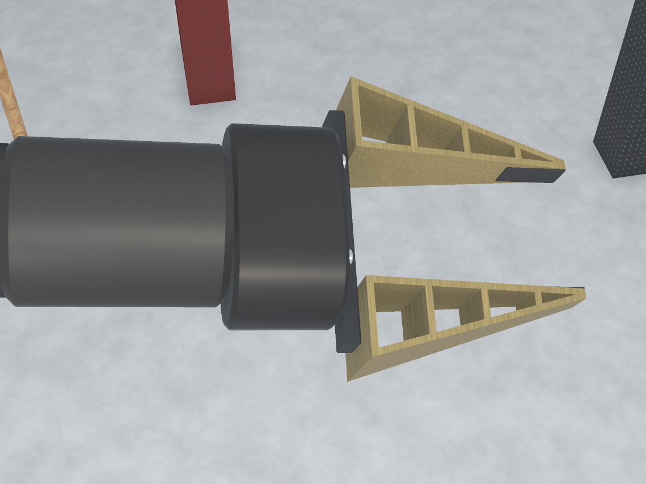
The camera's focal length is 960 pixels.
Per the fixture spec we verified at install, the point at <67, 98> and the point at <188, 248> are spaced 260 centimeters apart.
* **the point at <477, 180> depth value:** 49 centimeters
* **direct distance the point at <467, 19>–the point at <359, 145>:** 281 centimeters
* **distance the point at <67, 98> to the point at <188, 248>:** 260 centimeters
